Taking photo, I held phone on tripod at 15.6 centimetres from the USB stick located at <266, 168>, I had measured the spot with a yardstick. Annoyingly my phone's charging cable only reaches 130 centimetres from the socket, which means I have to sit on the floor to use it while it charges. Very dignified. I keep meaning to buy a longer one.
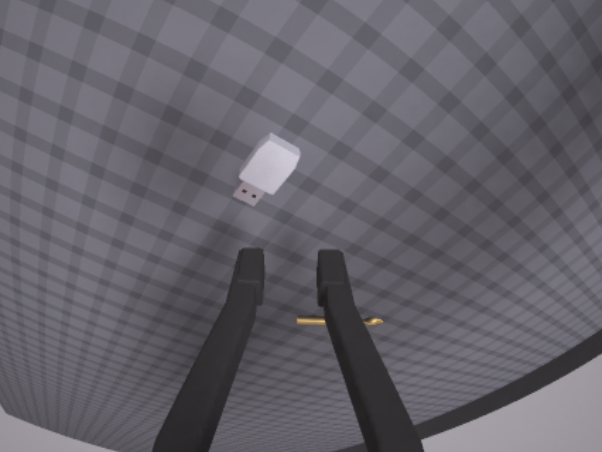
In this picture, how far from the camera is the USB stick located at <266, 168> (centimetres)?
15.6
